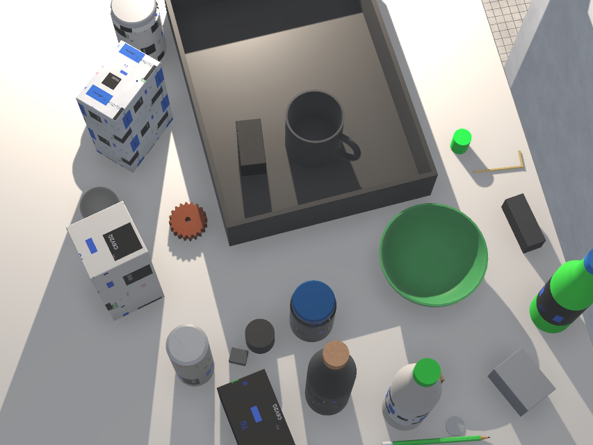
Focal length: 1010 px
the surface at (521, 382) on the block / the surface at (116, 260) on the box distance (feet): 1.8
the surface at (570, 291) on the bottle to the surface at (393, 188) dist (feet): 0.9
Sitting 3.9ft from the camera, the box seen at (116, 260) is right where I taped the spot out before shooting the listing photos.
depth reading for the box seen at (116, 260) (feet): 3.9
